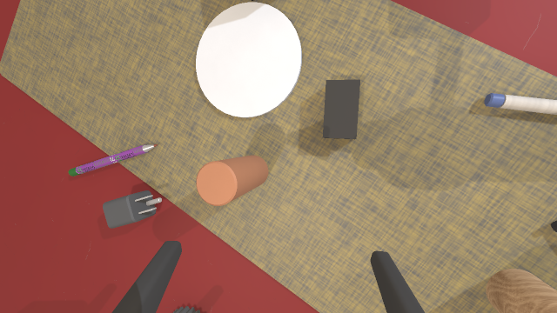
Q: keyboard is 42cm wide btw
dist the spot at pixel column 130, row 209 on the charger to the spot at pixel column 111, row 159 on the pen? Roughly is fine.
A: 7cm
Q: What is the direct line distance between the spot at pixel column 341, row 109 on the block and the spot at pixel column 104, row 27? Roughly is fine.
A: 27cm
